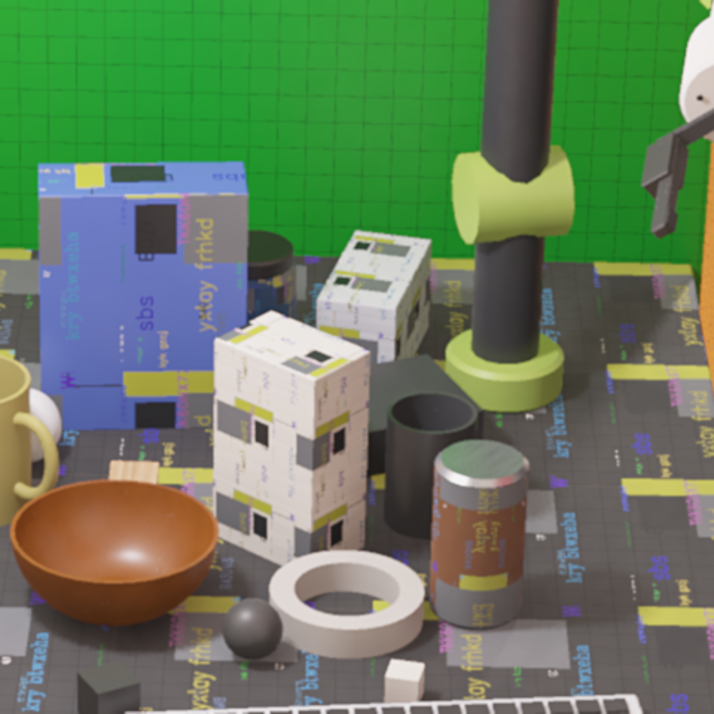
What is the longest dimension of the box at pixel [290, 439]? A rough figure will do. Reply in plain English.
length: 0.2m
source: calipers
0.2m, going by the figure you gave.
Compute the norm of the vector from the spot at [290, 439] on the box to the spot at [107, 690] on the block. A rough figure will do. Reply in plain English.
It comes to 0.3m.
